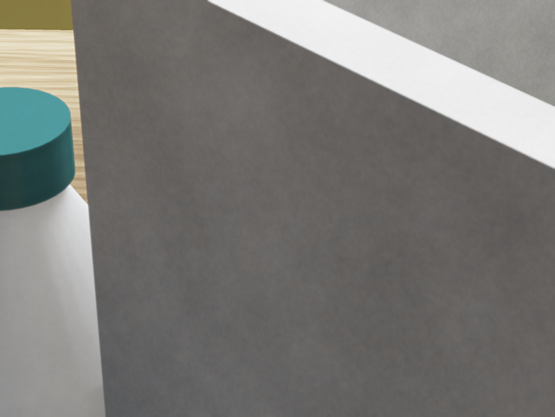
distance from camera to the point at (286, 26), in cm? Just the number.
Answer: 34.2
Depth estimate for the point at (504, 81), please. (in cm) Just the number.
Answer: 45.8
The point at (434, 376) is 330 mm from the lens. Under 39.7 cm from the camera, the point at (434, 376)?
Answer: Yep
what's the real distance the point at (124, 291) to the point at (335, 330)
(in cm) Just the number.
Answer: 6.3
